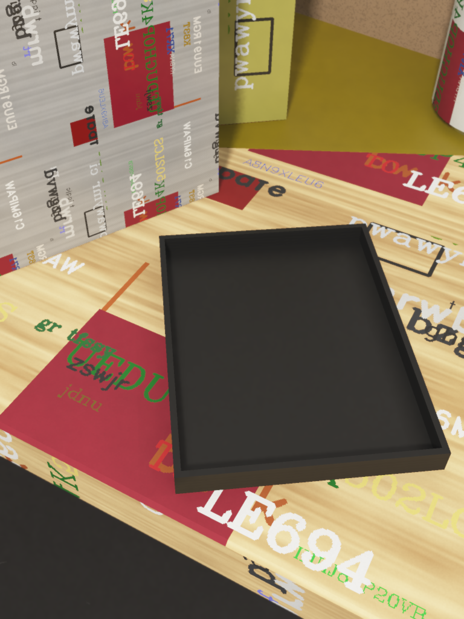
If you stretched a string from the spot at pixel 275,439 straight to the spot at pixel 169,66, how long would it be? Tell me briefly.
approx 0.18 metres
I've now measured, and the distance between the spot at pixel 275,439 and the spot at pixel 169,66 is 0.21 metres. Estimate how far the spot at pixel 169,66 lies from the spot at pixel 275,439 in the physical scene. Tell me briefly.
0.21 metres
